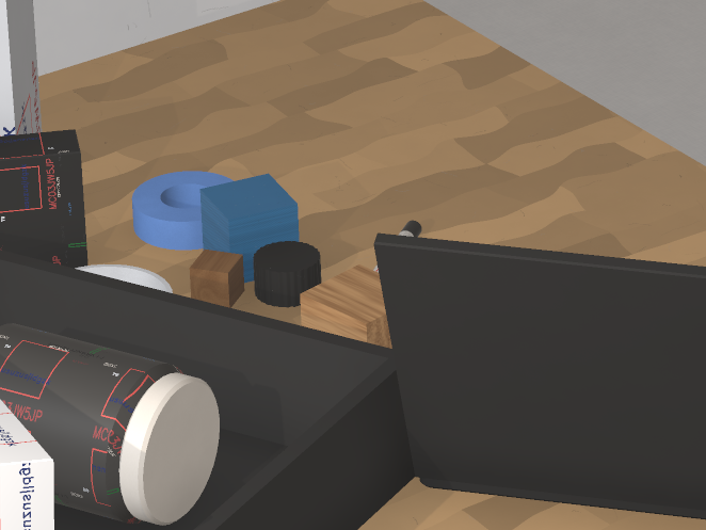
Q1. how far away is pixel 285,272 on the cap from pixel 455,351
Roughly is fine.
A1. That's roughly 0.3 meters.

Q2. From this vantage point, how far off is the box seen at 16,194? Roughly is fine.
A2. 2.9 meters from the camera.

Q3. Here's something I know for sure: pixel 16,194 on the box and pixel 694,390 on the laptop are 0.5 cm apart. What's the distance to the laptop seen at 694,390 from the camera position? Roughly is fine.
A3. Looks like 2.6 meters.

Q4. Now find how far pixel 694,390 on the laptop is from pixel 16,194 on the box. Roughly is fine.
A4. That 0.5 cm doesn't fit this picture. I'd estimate 0.5 meters.

